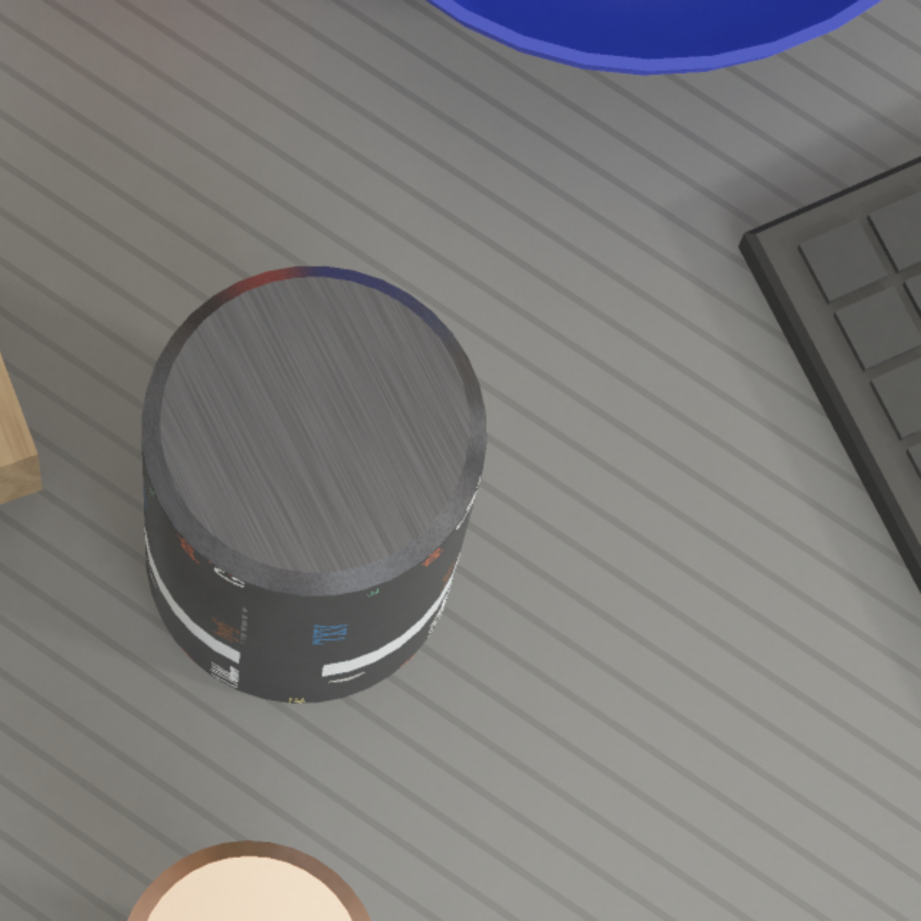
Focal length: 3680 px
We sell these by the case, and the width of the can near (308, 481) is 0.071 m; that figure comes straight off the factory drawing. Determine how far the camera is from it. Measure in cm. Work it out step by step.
Real span: about 7.1 cm (your figure)
Opposite edges: (143, 484), (478, 484)
Span in pixels = 478 - 143 = 335 px
Depth = focal length * real span / span in pixels = 3680 * 7.1 / 335 = 78.0 cm
